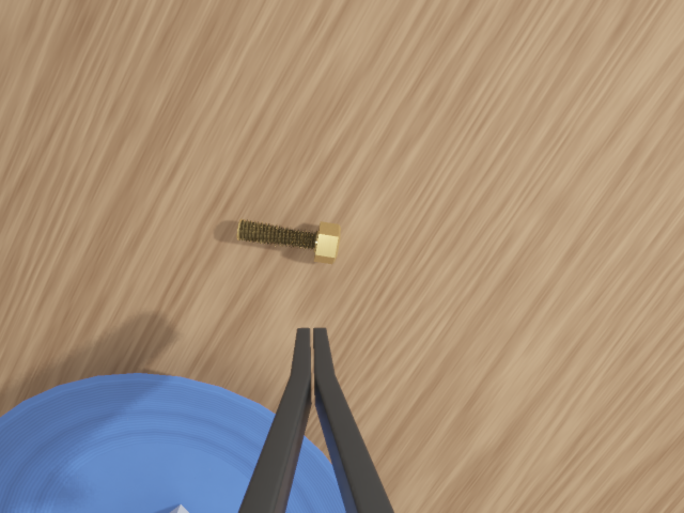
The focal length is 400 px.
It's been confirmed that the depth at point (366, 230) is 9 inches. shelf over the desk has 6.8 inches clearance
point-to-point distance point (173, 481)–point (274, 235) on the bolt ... 7 inches
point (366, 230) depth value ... 9 inches
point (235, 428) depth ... 9 inches
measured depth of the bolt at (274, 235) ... 8 inches
